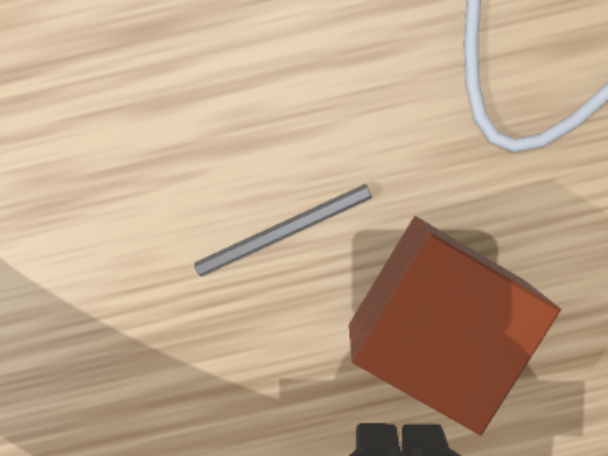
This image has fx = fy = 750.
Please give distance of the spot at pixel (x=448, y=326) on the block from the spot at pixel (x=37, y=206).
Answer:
Around 17.9 cm, point to point.
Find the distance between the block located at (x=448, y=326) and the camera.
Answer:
The depth is 26.5 cm.
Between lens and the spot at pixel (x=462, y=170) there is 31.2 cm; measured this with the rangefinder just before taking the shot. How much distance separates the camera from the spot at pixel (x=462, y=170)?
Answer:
It's 31.2 cm away.
